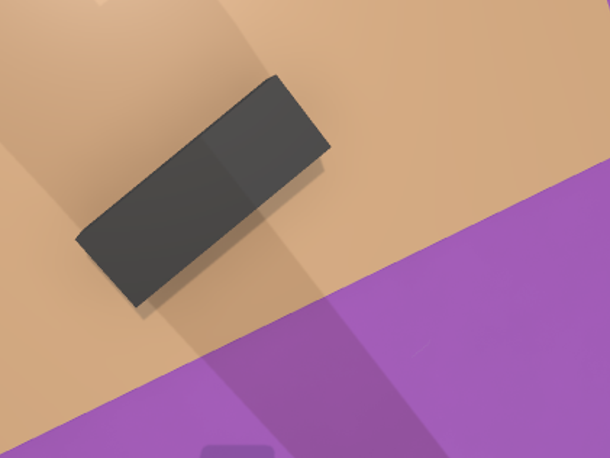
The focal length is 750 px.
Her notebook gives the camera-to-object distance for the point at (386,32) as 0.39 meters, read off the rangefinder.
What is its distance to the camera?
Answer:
0.39 meters
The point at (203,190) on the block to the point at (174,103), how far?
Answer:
About 0.054 meters
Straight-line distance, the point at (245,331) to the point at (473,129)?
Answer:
About 0.162 meters
